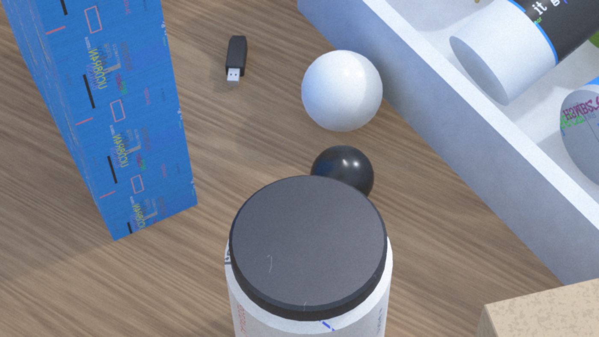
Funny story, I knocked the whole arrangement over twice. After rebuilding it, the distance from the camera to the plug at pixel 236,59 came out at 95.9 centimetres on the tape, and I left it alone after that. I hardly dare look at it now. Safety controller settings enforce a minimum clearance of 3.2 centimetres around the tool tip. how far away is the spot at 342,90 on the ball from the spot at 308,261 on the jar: 25.3 centimetres
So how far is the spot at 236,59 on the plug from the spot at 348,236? 34.5 centimetres
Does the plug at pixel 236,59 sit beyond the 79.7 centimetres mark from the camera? yes
